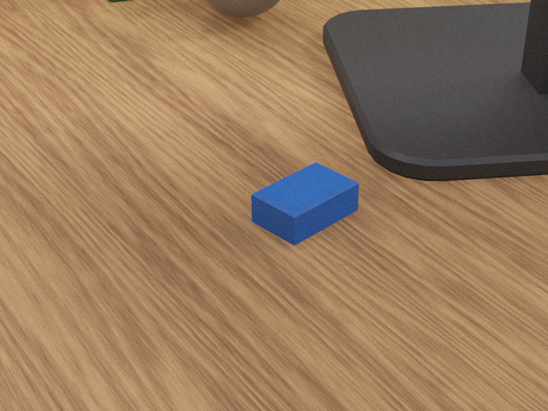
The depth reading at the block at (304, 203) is 0.35m.
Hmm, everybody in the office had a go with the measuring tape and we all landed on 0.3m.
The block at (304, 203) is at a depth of 0.3m.
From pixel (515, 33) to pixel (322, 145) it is 0.12m.
